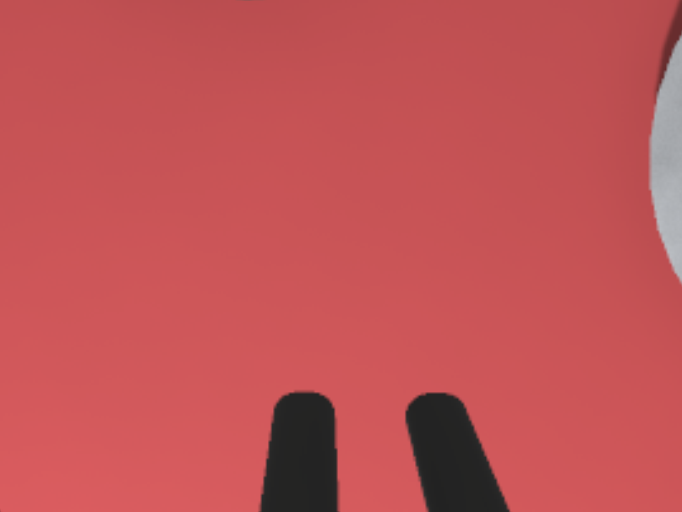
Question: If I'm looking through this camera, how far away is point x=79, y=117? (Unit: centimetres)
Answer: Approx. 29.9 cm

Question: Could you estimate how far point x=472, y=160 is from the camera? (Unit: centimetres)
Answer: Approx. 30 cm

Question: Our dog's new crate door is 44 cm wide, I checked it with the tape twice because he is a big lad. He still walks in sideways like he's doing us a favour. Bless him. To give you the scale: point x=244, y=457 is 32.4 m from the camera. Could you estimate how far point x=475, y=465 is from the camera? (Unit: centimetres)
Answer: Approx. 13 cm

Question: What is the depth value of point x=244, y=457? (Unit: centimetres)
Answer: Roughly 32.4 cm. The 32.4 m figure must have the wrong number or unit.

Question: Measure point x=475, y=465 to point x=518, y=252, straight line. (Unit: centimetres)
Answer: Approx. 18.5 cm

